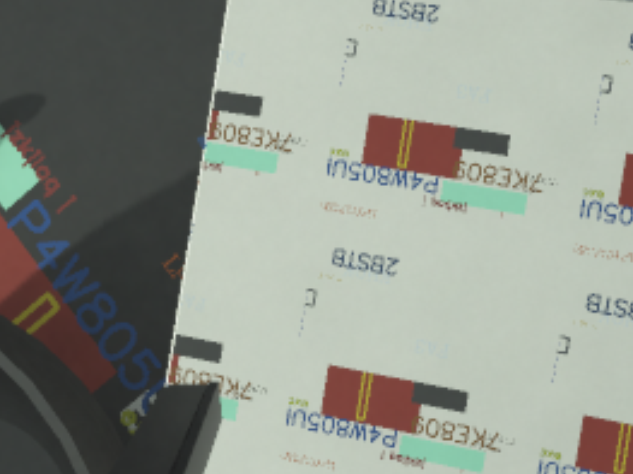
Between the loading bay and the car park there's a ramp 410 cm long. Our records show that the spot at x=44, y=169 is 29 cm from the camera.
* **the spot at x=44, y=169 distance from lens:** 29 cm.
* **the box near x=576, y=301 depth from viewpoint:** 16.1 cm.
